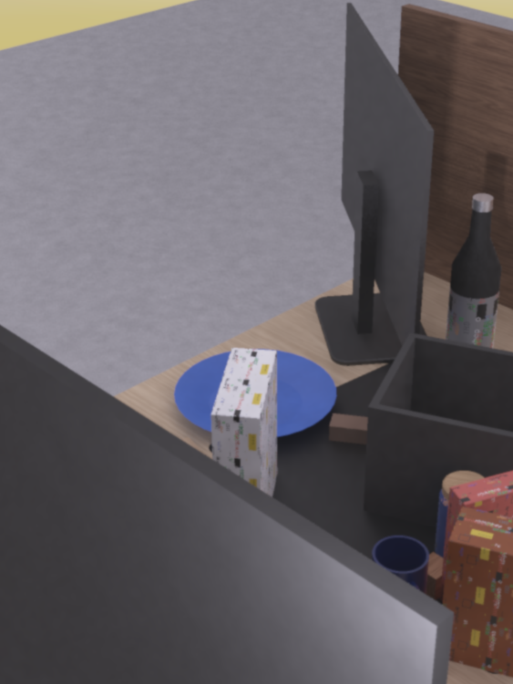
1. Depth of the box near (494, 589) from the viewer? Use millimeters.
1336
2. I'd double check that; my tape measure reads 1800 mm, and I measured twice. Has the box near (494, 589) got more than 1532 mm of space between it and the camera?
yes
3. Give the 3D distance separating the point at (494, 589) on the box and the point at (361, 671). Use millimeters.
530
